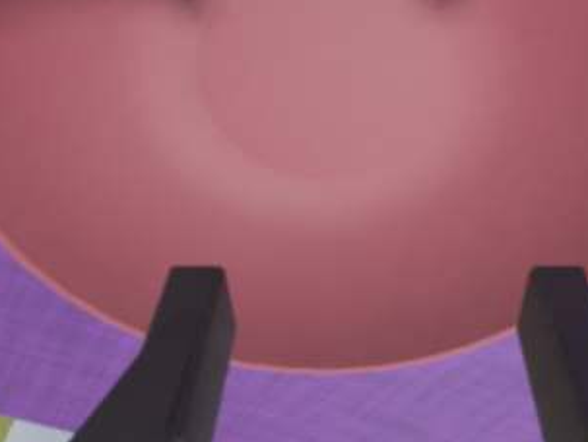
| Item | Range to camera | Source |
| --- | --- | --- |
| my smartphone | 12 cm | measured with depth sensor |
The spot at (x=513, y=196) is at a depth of 18.5 cm.
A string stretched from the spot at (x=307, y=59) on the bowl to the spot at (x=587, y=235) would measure 9.7 cm.
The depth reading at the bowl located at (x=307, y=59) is 17.1 cm.
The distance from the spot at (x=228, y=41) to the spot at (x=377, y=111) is 4.9 cm.
